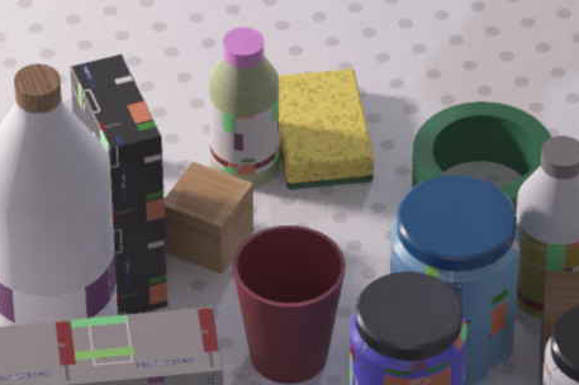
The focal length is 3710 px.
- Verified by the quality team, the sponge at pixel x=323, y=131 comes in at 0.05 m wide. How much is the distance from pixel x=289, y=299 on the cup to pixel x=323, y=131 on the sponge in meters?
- A straight line from pixel x=289, y=299 on the cup to pixel x=323, y=131 on the sponge would be 0.14 m long.
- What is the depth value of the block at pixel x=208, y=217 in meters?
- The camera sees the block at pixel x=208, y=217 at a depth of 2.04 m.
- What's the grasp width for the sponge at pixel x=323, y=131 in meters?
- In reality, the sponge at pixel x=323, y=131 is 0.05 m wide.
